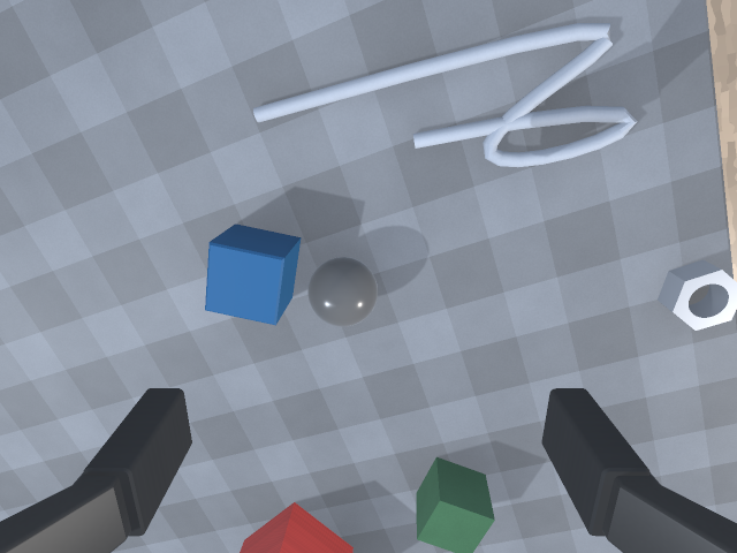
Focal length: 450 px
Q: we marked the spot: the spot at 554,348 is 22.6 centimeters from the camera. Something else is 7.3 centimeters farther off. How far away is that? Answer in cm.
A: 29.9
